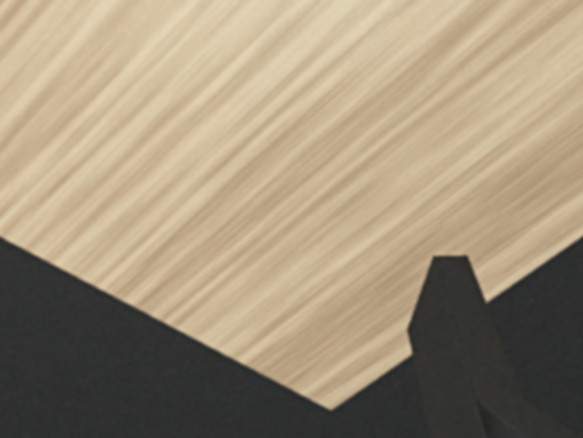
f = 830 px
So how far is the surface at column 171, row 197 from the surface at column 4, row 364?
155.4 centimetres
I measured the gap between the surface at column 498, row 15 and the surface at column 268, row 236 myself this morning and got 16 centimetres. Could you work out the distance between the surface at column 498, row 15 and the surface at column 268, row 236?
Straight line: 16 centimetres.
